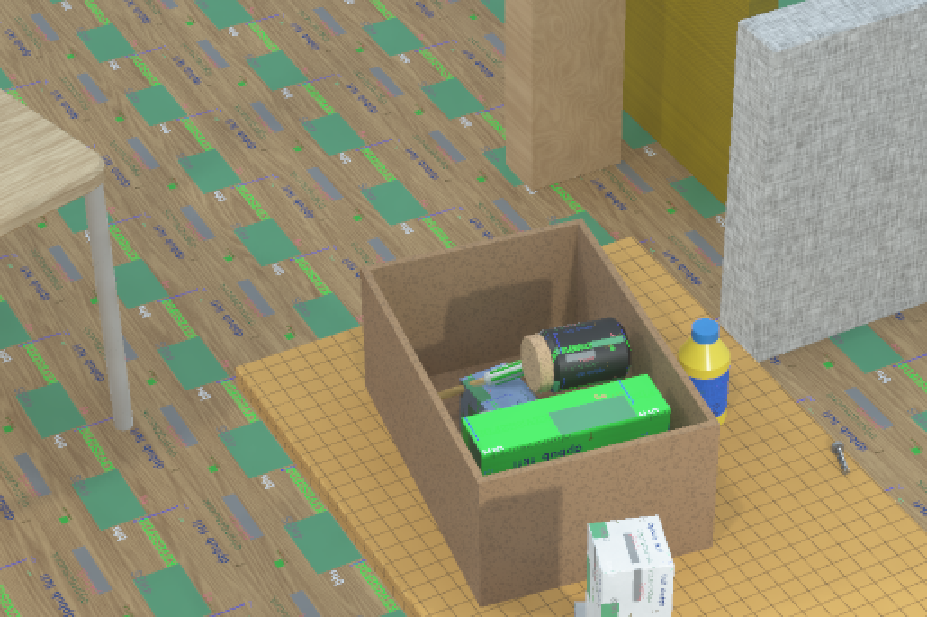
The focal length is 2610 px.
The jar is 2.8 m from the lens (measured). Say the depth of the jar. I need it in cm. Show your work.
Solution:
Depth ≈ 280.0 cm (as stated)
There's nothing to calculate: the depth is 280.0 cm.
